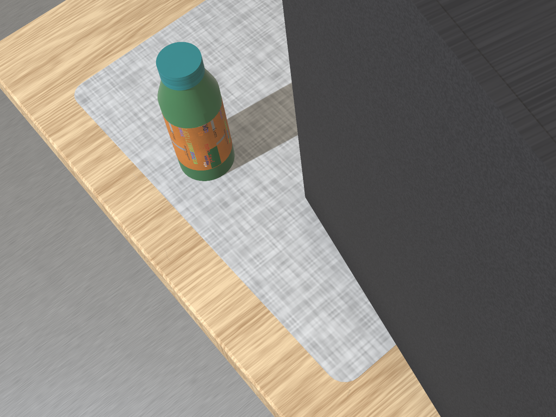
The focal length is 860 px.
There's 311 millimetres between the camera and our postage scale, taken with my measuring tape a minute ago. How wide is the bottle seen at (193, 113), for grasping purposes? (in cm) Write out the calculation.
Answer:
Distance ≈ 58.8 cm
Edges: (164, 120), (222, 102)
Size in the image = sqrt((222 - 164)^2 + (120 - 102)^2) = 61 px
Actual size = distance * size in the image / focal length = 58.8 * 61 / 860 = 4.2 cm
